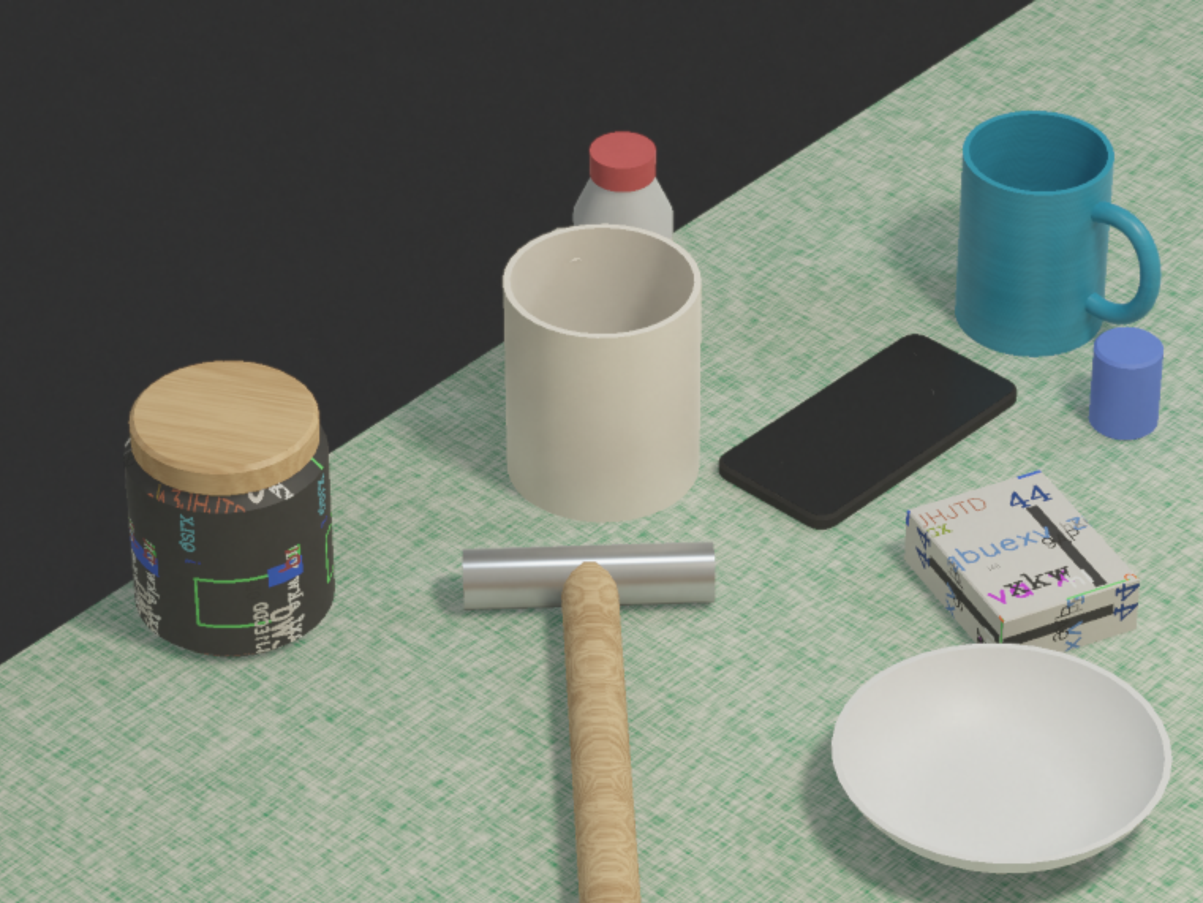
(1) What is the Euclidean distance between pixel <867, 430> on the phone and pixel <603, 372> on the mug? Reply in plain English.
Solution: As the crow flies, pixel <867, 430> on the phone to pixel <603, 372> on the mug is 0.15 m.
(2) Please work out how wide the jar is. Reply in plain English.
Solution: Edge to edge, the jar spans 0.09 m.
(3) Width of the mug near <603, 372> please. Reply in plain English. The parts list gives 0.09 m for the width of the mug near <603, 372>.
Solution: The width of the mug near <603, 372> is 0.09 m.
